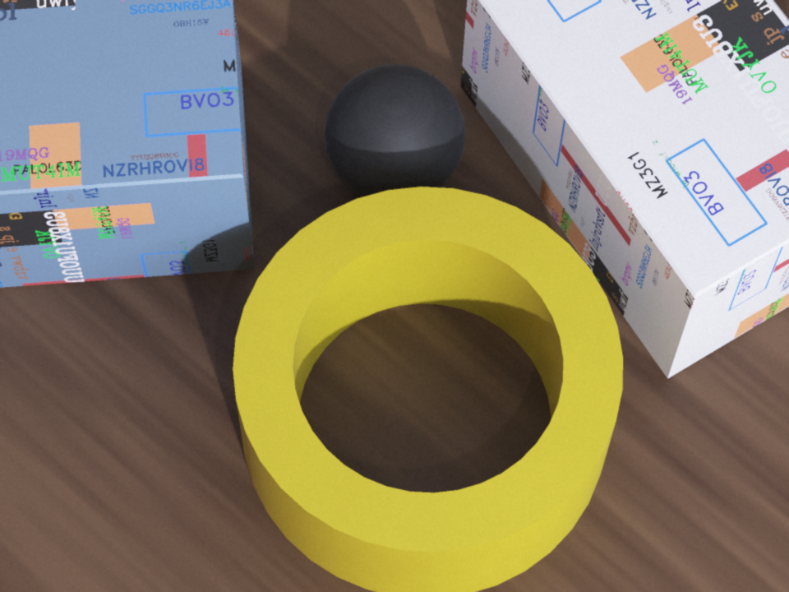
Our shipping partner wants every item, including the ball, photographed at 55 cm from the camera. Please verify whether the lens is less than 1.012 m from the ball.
yes
